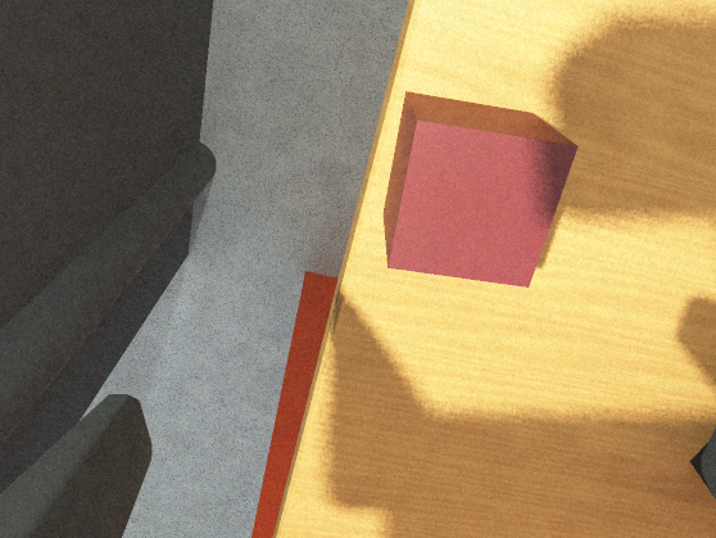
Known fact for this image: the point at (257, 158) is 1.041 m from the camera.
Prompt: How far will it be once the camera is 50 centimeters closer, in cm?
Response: 54.1 centimeters

